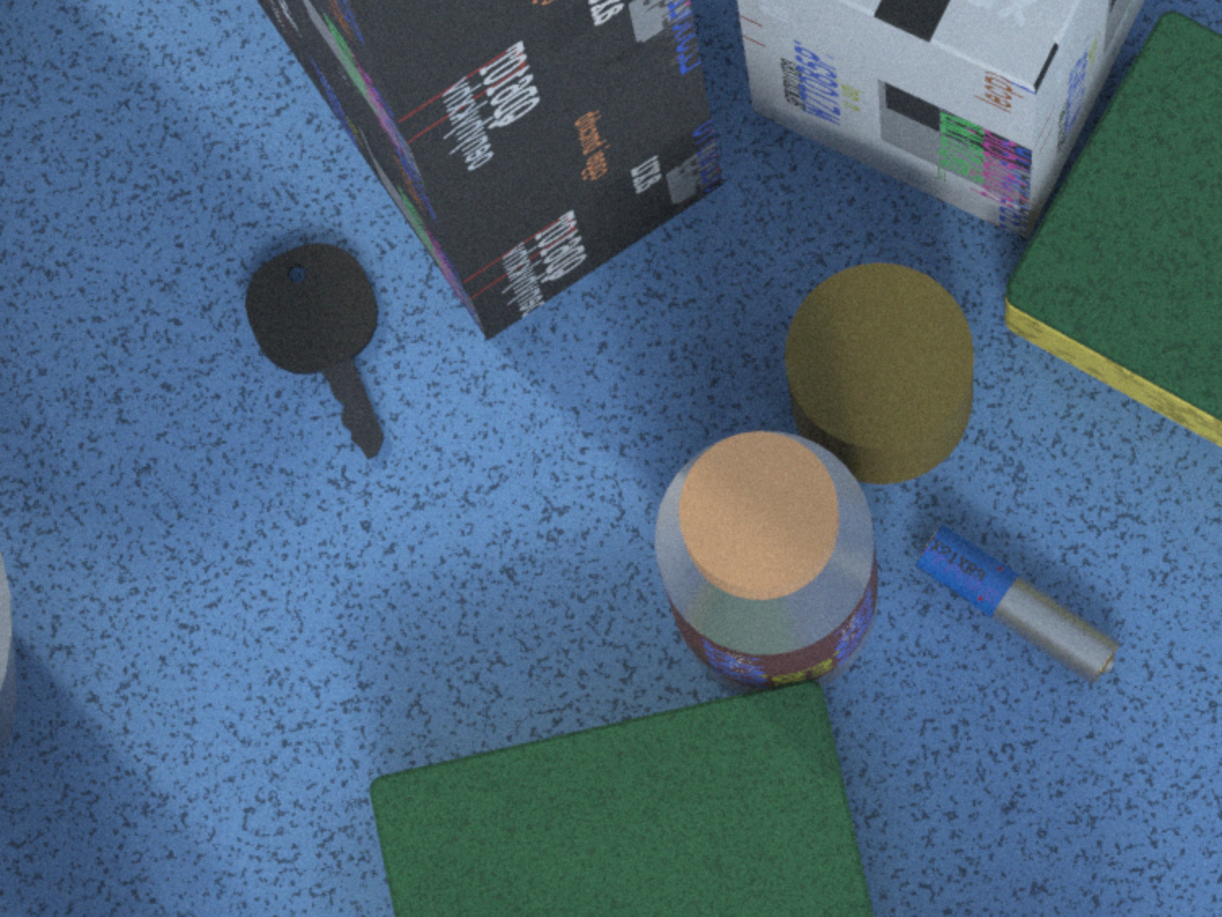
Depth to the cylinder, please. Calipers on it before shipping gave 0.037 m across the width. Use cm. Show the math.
Physical span = 3.7 cm (as stated)
Opposite edges: (787, 373), (972, 373)
Apparent span = 972 - 787 = 185 px
Focal length ≈ 5580 px
Distance from the camera = focal length * physical span / apparent span = 5580 * 3.7 / 185 = 111.6 cm
